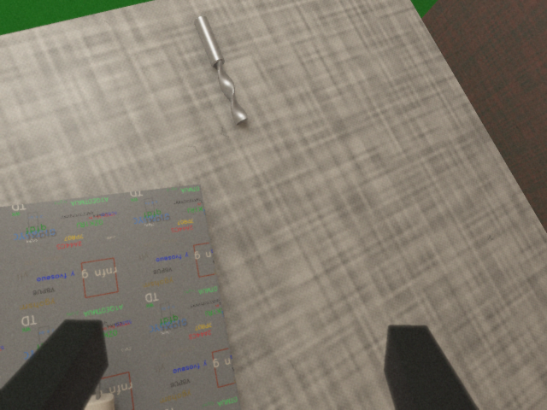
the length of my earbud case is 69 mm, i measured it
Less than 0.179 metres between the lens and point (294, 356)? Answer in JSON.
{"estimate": false}
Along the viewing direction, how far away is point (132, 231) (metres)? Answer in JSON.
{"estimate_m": 0.232}
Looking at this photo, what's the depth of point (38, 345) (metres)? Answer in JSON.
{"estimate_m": 0.206}
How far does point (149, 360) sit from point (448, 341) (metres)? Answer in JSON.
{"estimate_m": 0.181}
